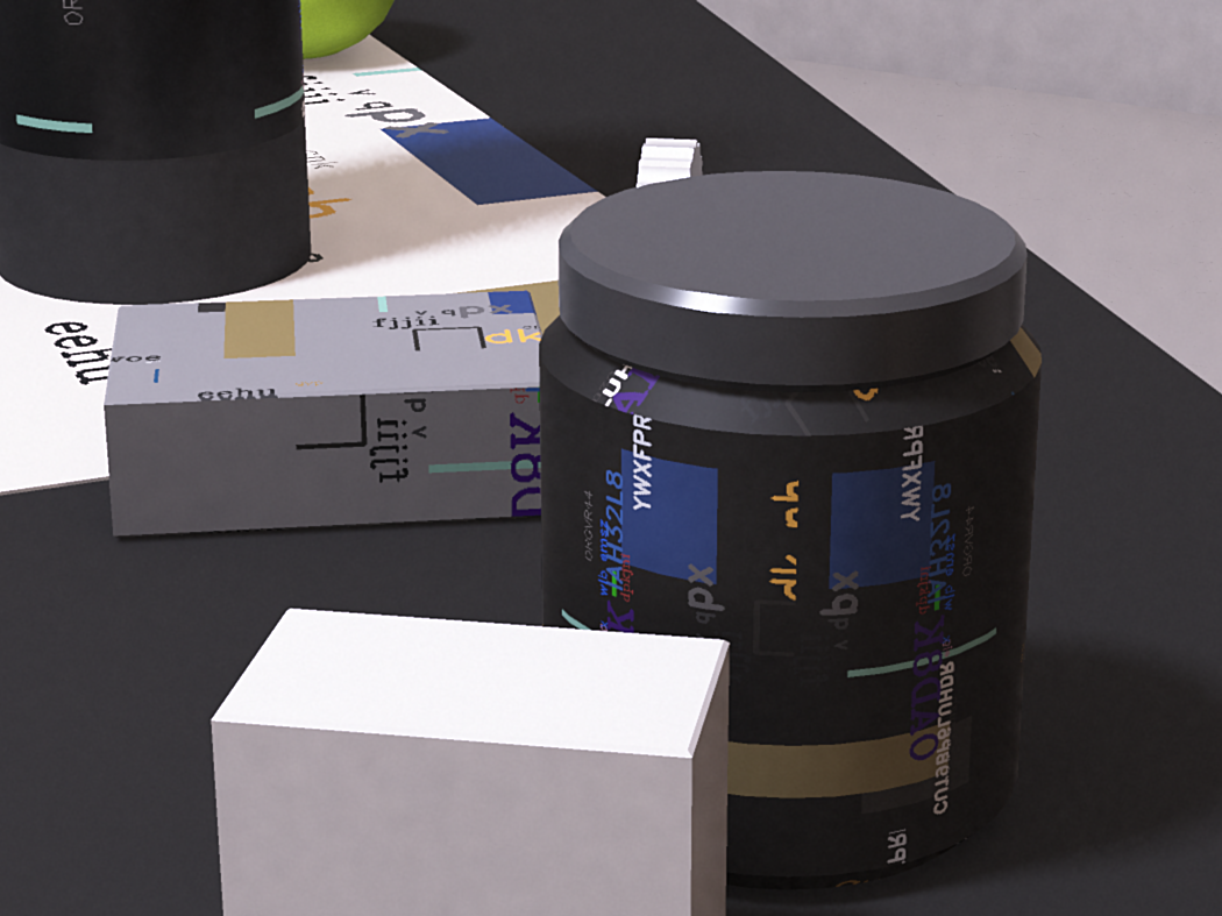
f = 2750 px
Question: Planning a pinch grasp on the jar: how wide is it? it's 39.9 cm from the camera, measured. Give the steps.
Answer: Distance ≈ 39.9 cm (from the question)
Edge pixels: (541, 530), (1031, 530)
Apparent size = 1031 − 541 = 490 px
Real size = distance × apparent size / focal length = 39.9 × 490 / 2750 = 7.1 cm
